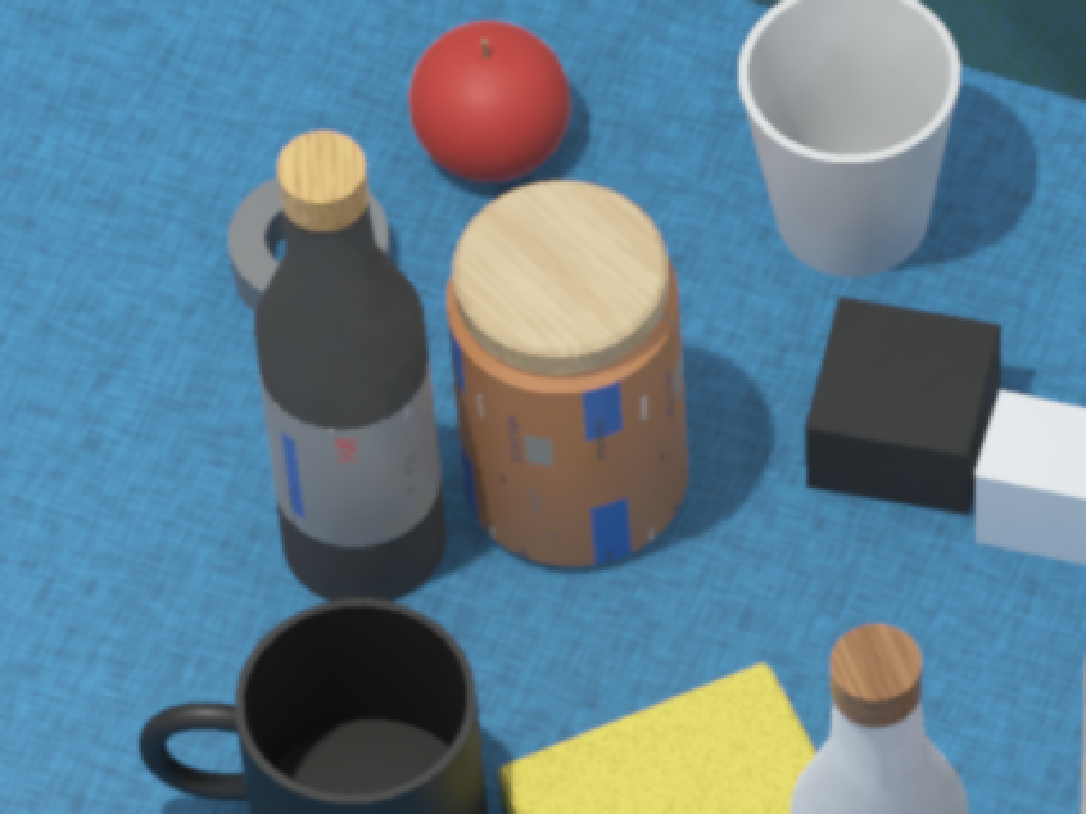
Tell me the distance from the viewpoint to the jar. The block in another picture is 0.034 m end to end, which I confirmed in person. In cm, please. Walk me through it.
Real size ≈ 8.0 cm
Edge pixels: (456, 379), (682, 366)
Size in pixels = √((682 - 456)² + (379 - 366)²) = 226 px
Focal length ≈ 8490 px
Depth = focal length × real size / size in pixels = 8490 × 8.0 / 226 = 300.5 cm
